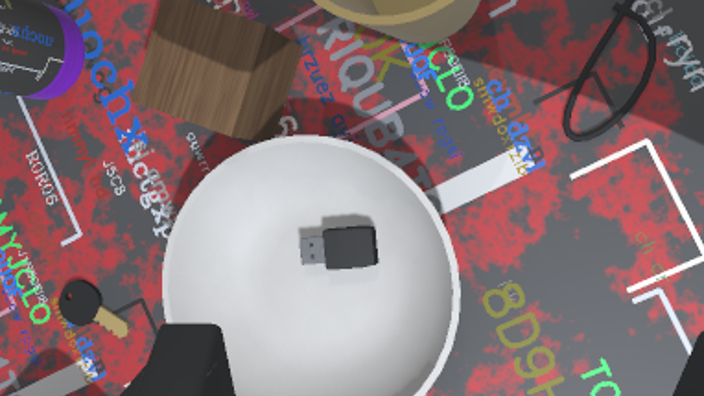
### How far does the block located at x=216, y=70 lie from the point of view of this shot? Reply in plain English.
27.3 centimeters, roughly.

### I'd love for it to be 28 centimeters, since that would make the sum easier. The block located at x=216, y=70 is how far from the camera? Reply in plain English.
The camera is 27.3 centimeters from the block located at x=216, y=70.

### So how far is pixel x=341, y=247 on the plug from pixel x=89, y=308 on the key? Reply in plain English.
Looks like 13.8 centimeters.

